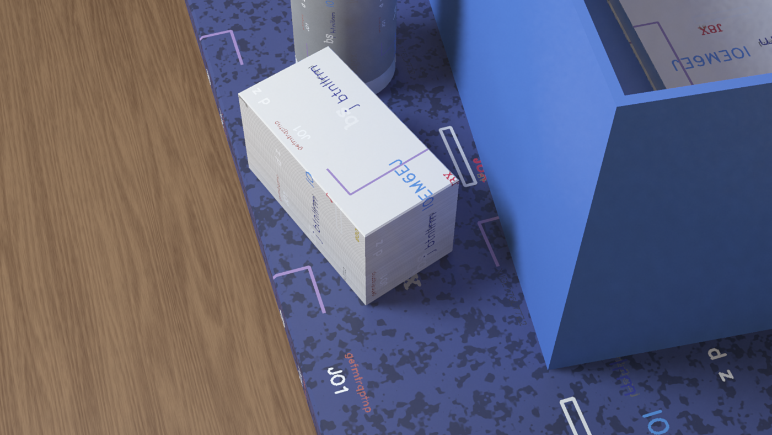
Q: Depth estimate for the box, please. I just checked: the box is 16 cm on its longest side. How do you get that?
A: Real size = 16.0 cm (from the question)
Opposite edges: (271, 76), (430, 264)
Size in the image = √((430 - 271)² + (264 - 76)²) = 246 px
Focal length ≈ 1150 px
Depth = focal length × real size / size in the image = 1150 × 16.0 / 246 = 74.8 cm
